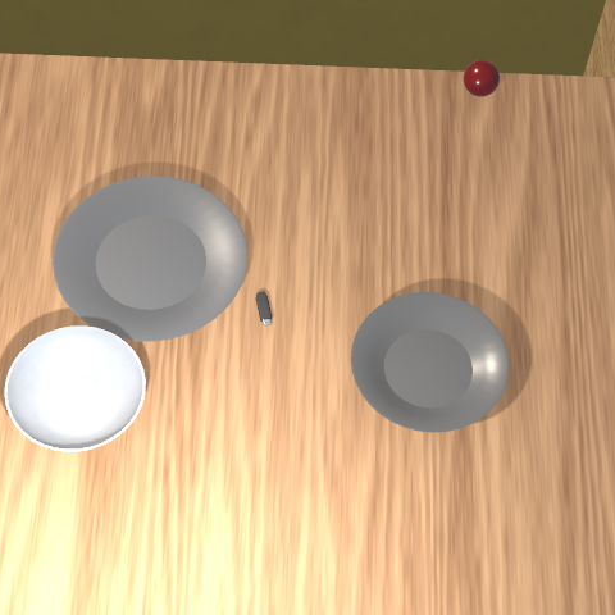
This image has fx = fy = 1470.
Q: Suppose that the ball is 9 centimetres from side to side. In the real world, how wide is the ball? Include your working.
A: Actual size ≈ 9.0 cm, as given
So the width is 9.0 cm.
